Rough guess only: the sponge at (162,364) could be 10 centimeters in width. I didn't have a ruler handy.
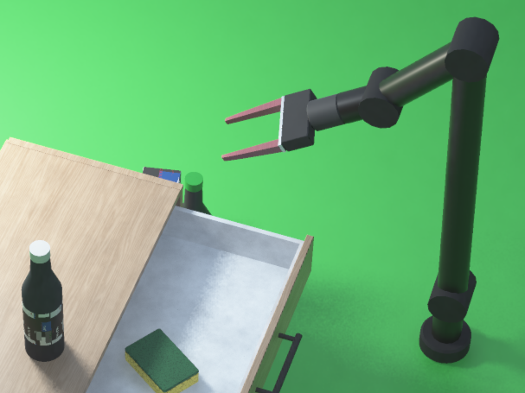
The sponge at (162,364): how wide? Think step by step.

Distance: about 360.3 cm
Endpoints: (145, 379), (178, 348)
Size in pixels = sqrt((178 - 145)^2 + (379 - 348)^2) = 45 px
Focal length: about 2330 px
Actual size = distance * size in pixels / focal length = 360.3 * 45 / 2330 = 7.0 cm
